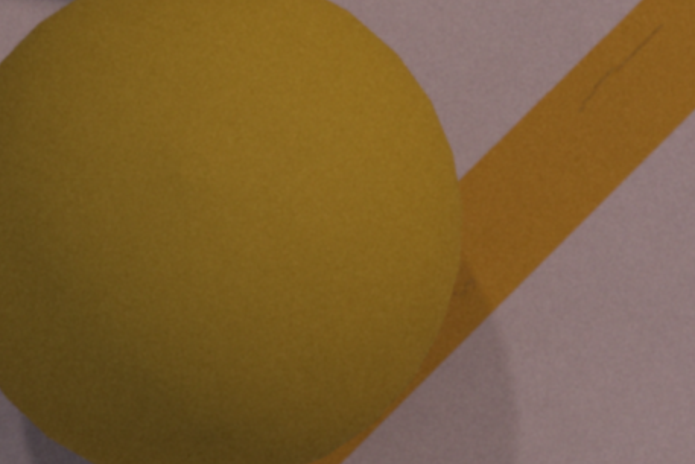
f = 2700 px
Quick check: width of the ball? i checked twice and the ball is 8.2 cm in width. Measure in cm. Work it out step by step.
Physical size ≈ 8.2 cm (your figure)
There's nothing to calculate: the width is 8.2 cm.
